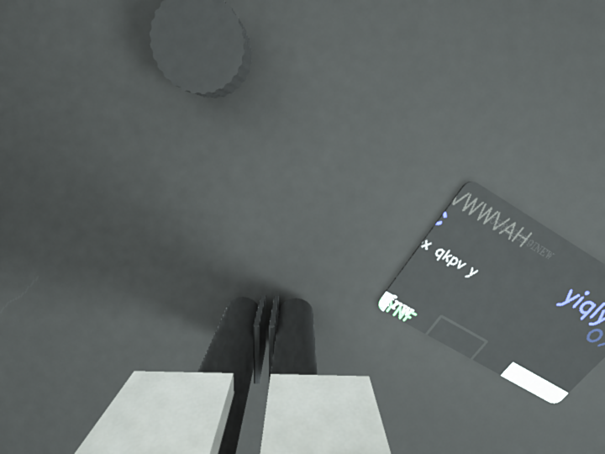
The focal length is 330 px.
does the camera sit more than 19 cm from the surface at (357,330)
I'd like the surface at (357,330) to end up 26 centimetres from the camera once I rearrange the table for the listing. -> no
